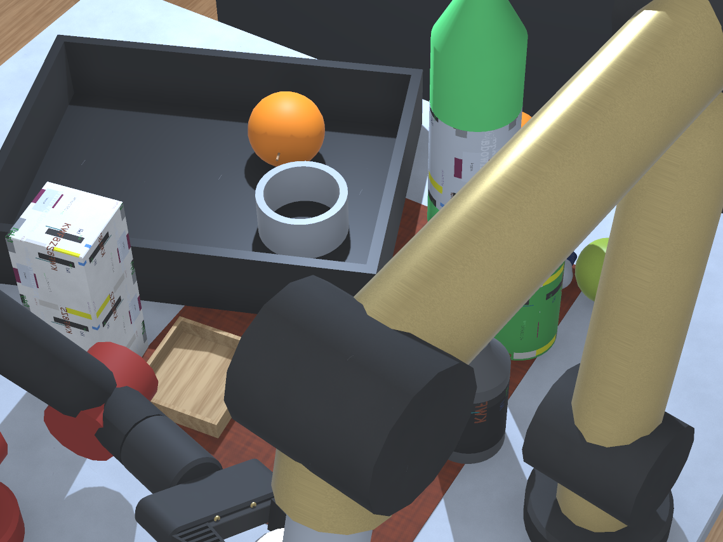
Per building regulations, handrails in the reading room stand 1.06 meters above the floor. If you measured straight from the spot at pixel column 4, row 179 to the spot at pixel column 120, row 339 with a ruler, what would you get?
Around 0.25 meters, point to point.
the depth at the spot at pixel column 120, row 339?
Its depth is about 1.39 meters.
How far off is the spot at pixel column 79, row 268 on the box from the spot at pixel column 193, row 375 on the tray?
Around 0.19 meters.
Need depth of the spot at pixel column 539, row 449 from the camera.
1.23 meters from the camera.
